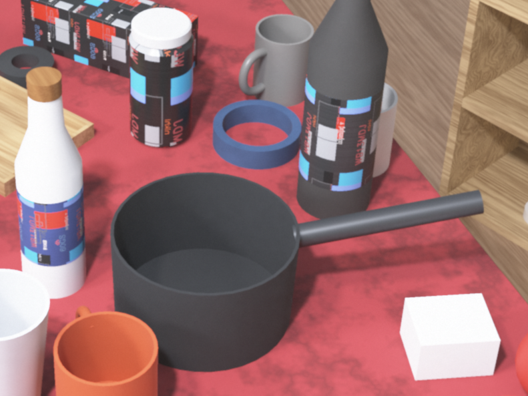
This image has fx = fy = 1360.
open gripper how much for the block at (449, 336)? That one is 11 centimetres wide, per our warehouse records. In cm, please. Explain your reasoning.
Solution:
Actual size ≈ 11.0 cm, as given
So the width is 11.0 cm.
